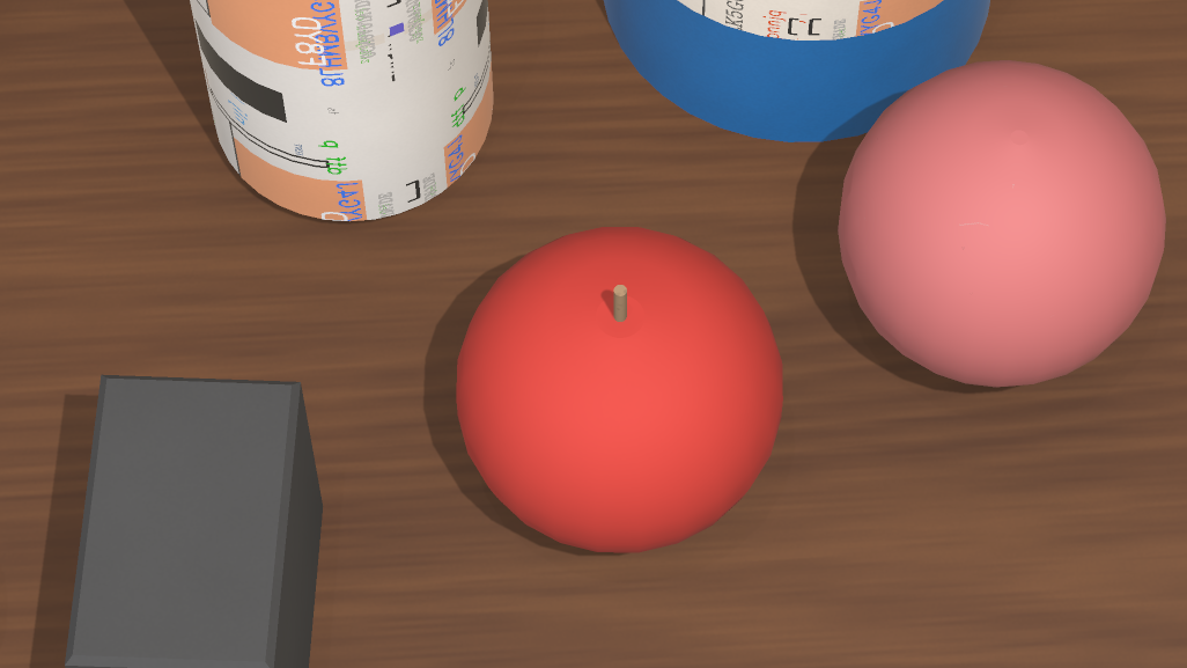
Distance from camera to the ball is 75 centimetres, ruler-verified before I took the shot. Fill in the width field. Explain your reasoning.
Distance ≈ 75.0 cm (as stated)
Endpoints: (841, 203), (1163, 243)
Size in the image = √((1163 − 841)² + (243 − 203)²) = 324 px
Focal length ≈ 3290 px
True size = distance × size in the image / focal length = 75.0 × 324 / 3290 = 7.4 cm
